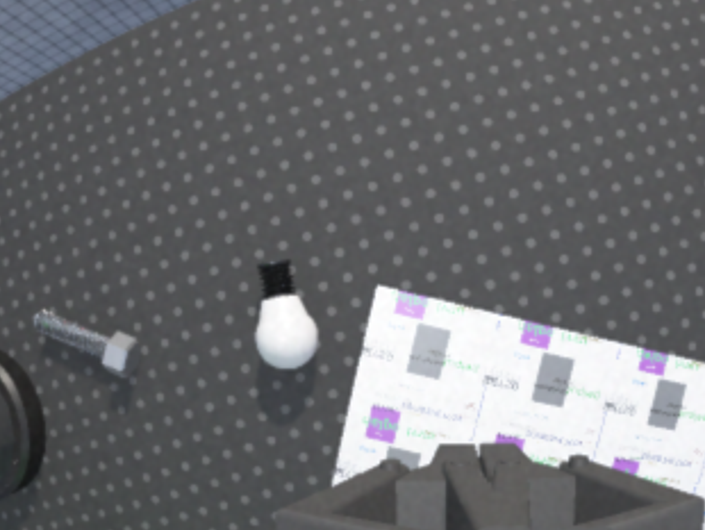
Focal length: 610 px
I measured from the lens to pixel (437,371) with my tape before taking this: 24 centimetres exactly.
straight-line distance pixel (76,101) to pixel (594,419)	28 centimetres
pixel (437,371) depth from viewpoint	24 centimetres
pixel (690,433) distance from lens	22 centimetres
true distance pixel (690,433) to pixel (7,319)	32 centimetres
